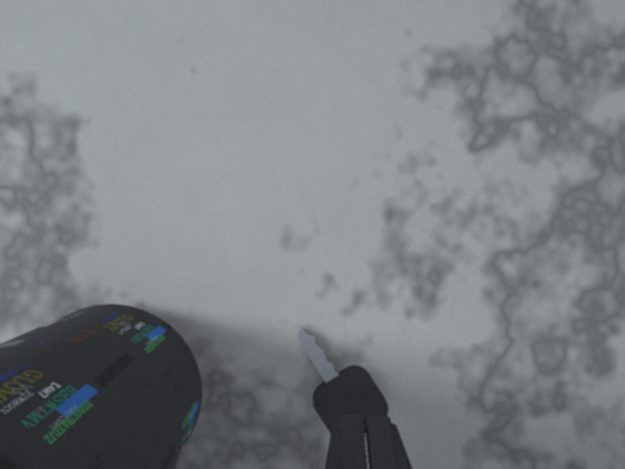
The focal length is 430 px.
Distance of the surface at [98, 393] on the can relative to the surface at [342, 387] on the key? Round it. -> 10 centimeters
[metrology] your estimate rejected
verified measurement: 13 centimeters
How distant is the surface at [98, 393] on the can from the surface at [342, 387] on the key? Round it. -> 13 centimeters
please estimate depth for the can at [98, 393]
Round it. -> 14 centimeters
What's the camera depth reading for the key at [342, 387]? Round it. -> 23 centimeters
